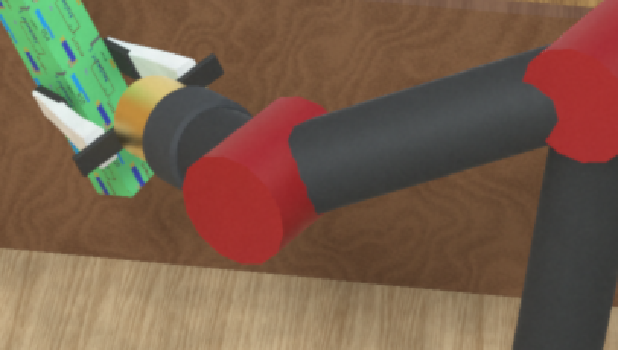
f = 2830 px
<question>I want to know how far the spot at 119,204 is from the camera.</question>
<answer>2.45 metres</answer>
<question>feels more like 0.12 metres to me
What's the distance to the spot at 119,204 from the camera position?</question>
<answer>2.45 metres</answer>
